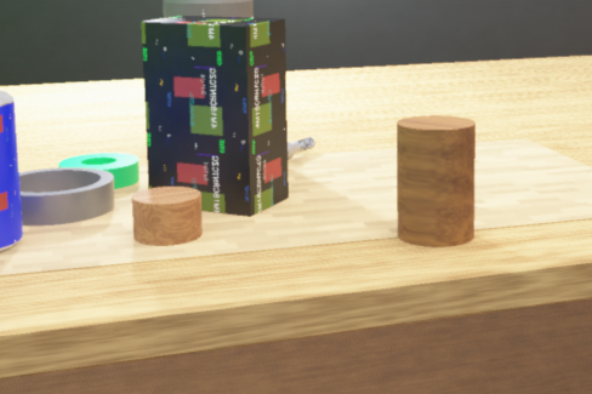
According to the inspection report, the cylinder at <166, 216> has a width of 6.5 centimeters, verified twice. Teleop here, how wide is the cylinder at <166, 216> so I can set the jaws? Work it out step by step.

Actual size = 6.5 cm (from the question)
No estimate is needed, so the answer is 6.5 cm.
